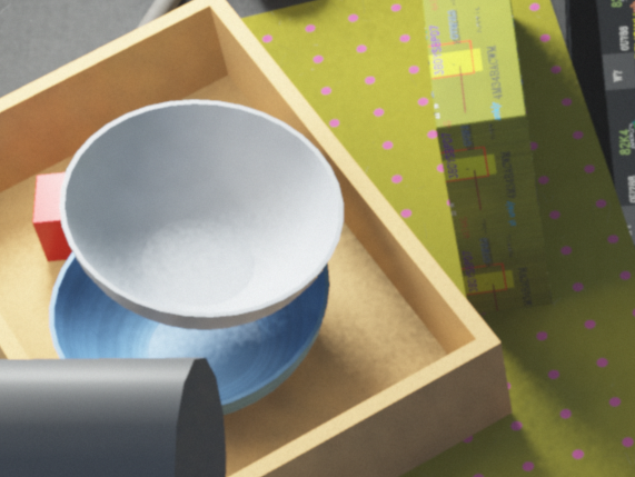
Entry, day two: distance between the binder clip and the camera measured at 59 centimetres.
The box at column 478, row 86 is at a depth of 154 centimetres.
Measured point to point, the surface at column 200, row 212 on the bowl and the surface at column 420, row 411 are 22 centimetres apart.
